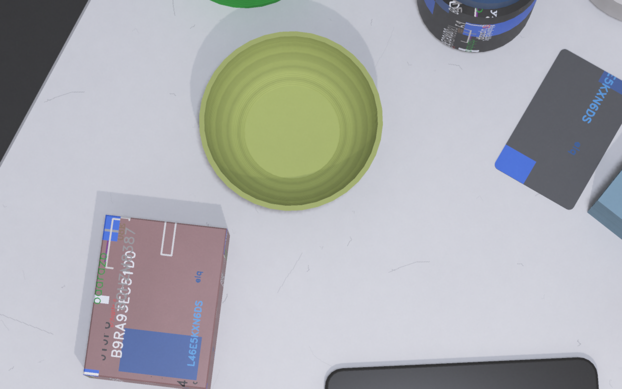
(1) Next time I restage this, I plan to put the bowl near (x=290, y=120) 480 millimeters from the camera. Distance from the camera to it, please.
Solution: about 1001 millimeters
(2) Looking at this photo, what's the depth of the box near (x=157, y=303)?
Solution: about 958 millimeters
